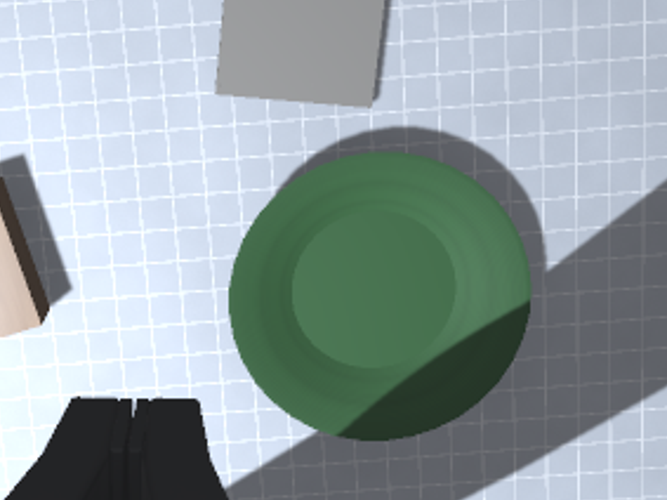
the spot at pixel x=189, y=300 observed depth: 447 mm
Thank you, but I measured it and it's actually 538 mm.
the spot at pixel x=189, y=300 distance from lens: 538 mm
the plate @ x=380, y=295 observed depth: 553 mm
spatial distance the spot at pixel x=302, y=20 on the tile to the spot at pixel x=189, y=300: 196 mm
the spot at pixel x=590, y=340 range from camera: 590 mm
